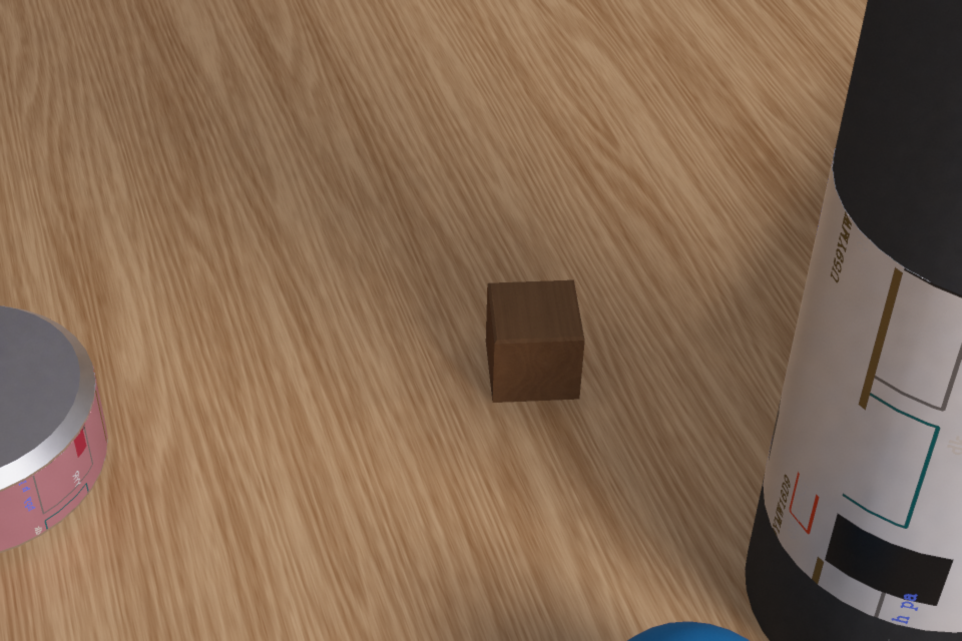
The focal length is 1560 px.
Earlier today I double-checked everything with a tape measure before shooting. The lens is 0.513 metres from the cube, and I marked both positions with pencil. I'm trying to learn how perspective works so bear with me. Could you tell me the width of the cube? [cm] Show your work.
Distance from the camera = 51.3 cm (given)
Edges: (486, 343), (583, 339)
Size in pixels = √((583 - 486)² + (343 - 339)²) = 97 px
Real size = distance from the camera · size in pixels / focal length = 51.3 · 97 / 1560 = 3.2 cm
